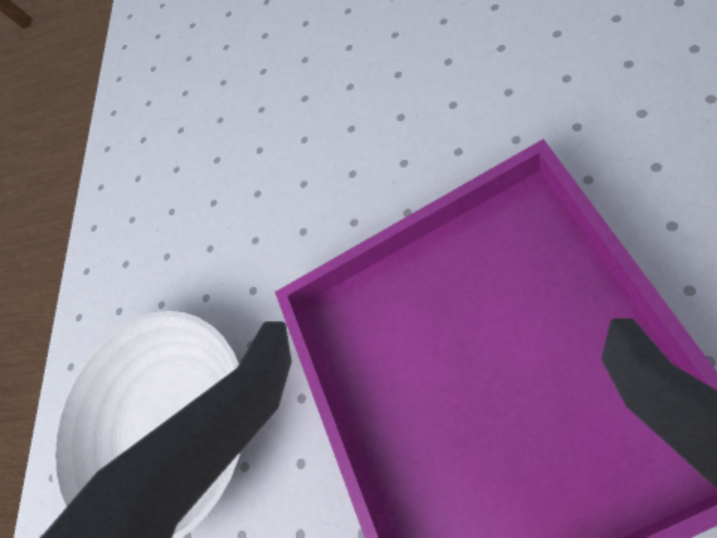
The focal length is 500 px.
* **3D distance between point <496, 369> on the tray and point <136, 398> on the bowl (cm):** 20.1
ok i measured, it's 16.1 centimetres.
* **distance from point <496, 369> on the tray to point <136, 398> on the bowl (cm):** 16.1
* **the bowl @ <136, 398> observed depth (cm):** 23.4
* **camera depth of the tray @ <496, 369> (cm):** 18.1
